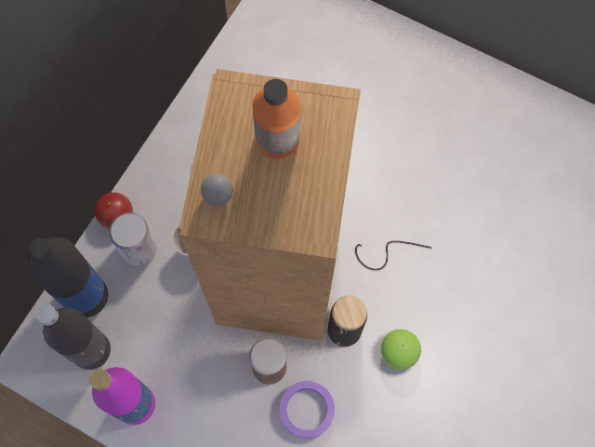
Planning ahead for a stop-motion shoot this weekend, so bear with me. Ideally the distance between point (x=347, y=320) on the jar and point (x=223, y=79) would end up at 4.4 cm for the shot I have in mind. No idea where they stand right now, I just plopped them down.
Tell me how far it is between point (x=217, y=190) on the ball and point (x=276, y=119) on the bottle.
Around 12.2 cm
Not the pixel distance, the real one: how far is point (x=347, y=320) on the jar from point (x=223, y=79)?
Around 50.2 cm
